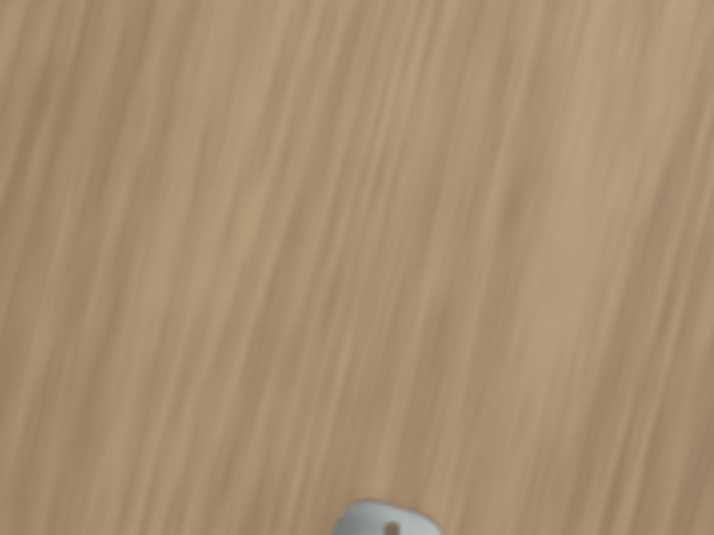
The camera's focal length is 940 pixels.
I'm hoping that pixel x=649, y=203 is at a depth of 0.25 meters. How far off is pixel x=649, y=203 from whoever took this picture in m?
About 0.213 meters

